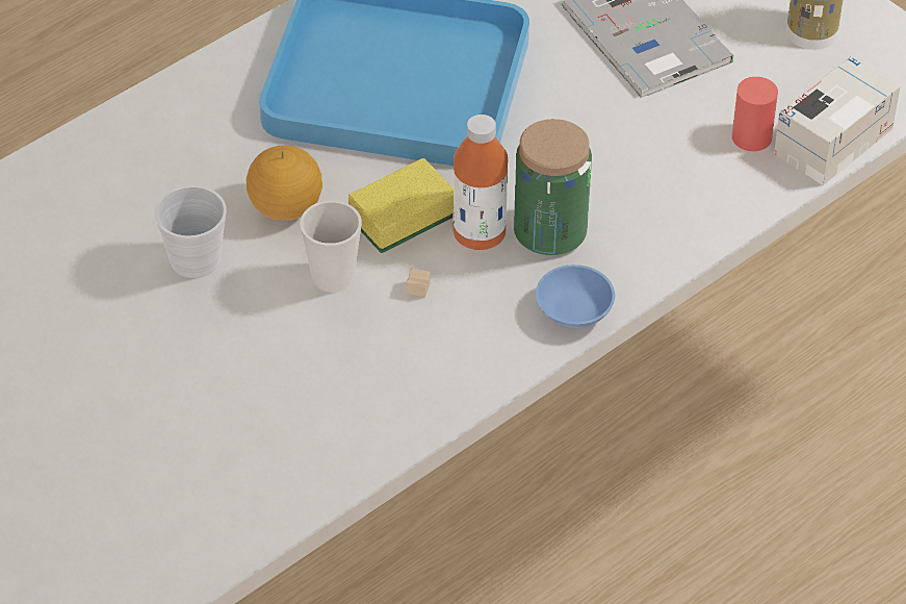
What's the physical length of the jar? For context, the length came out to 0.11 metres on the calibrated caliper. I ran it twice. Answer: 0.11 metres
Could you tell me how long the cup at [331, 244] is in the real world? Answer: 0.07 metres
